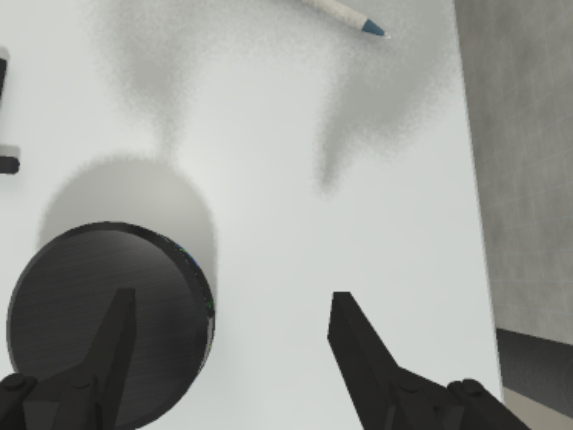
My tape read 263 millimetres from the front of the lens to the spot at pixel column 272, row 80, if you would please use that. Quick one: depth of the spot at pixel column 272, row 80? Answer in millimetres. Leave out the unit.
263
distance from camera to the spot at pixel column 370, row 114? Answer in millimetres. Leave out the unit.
263
